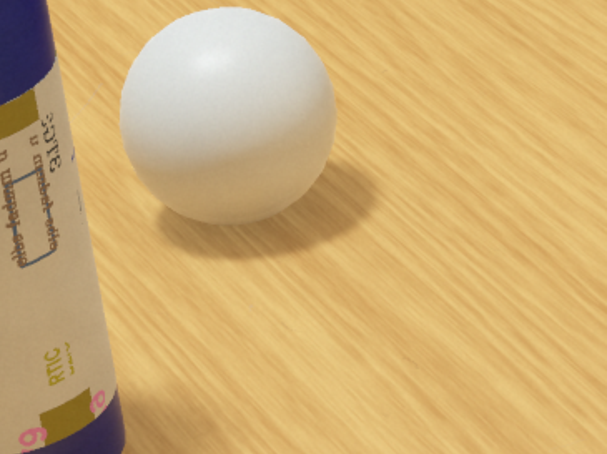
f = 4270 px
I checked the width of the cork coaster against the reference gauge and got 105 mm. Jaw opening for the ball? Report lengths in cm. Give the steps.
Depth ≈ 110.2 cm
Edges: (128, 76), (326, 155)
Apparent size = √((326 − 128)² + (155 − 76)²) = 213 px
Actual size = depth × apparent size / focal length = 110.2 × 213 / 4270 = 5.5 cm
